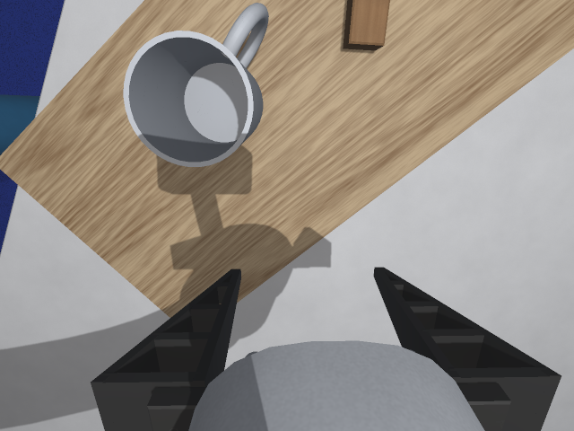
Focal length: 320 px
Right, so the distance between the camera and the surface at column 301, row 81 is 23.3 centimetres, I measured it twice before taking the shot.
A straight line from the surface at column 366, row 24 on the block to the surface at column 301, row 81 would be 5.5 centimetres long.
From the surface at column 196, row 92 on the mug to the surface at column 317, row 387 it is 22.7 centimetres.
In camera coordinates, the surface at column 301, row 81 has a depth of 23.3 centimetres.
